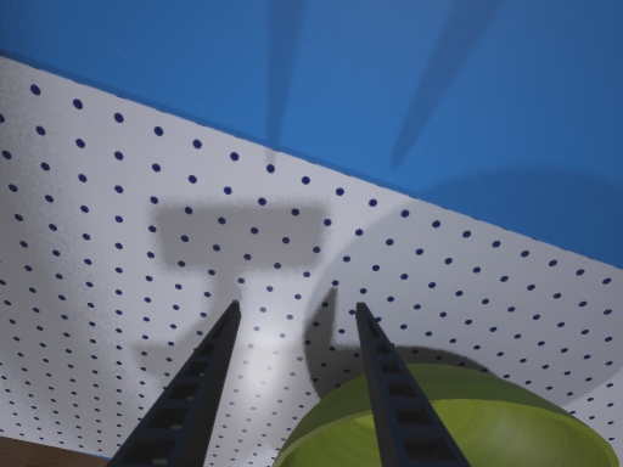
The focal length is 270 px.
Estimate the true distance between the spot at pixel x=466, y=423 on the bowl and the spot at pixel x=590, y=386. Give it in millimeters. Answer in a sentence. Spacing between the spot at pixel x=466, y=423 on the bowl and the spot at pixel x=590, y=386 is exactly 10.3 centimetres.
From the spot at pixel x=466, y=423 on the bowl to the spot at pixel x=590, y=386 it is 103 millimeters.

